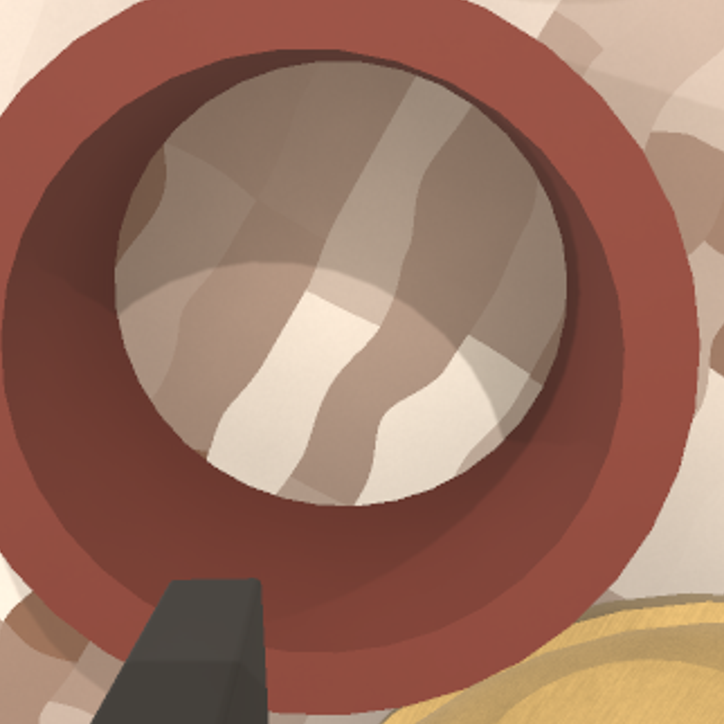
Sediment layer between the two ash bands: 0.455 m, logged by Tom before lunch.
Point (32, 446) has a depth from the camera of 0.133 m.
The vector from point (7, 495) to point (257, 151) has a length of 0.068 m.
